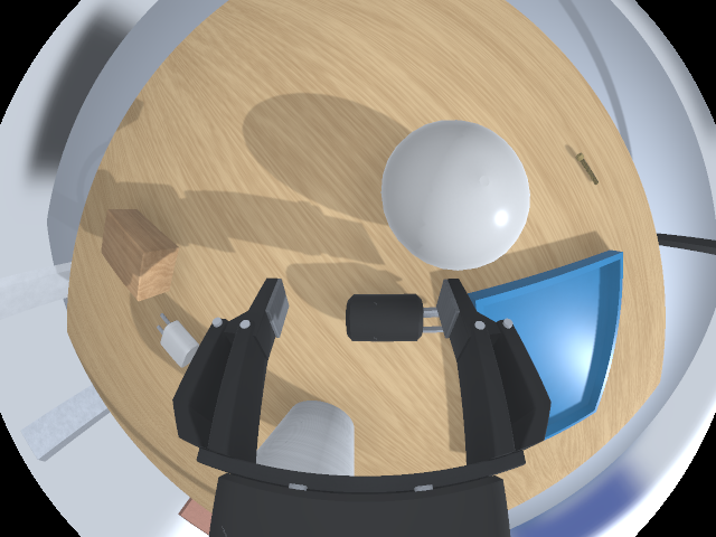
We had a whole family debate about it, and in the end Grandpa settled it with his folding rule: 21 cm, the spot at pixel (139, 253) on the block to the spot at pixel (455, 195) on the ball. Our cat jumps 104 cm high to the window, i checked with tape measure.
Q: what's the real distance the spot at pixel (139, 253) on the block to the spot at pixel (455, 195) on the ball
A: 21 cm
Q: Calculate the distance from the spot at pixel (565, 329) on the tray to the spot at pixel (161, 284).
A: About 34.8 cm
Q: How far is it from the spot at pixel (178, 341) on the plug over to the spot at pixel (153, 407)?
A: About 21.9 cm
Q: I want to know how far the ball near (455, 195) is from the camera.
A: About 7.4 cm
